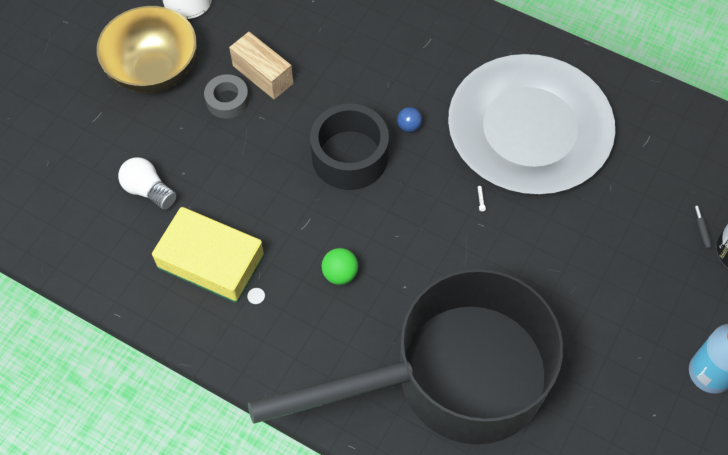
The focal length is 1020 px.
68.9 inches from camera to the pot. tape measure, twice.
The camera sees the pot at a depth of 68.9 inches.
